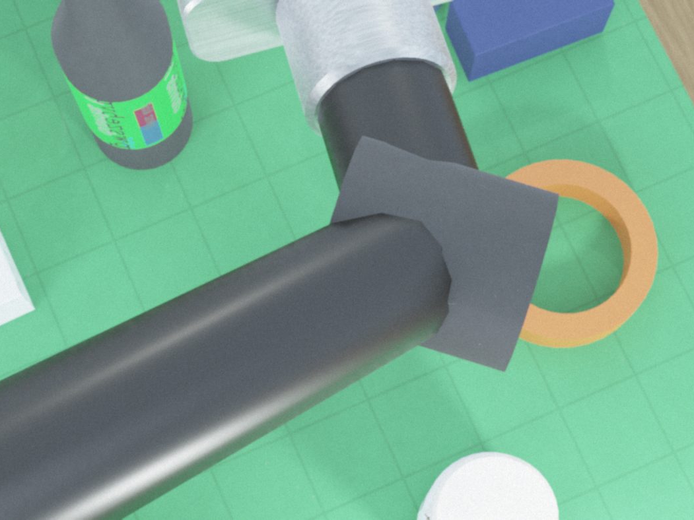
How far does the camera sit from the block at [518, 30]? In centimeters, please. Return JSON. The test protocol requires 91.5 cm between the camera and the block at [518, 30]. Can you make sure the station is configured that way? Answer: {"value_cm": 87.7}
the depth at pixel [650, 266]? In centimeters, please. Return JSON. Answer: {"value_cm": 86.3}
